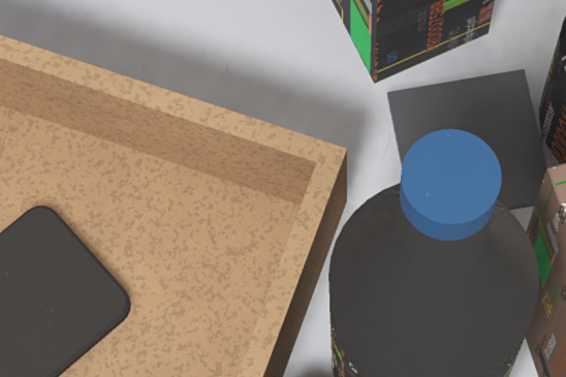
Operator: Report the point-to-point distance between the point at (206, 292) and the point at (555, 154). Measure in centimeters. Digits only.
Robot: 17.8
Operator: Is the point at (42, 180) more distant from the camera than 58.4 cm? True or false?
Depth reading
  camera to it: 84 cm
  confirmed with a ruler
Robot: True
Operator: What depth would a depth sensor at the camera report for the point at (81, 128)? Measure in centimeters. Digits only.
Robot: 84.2
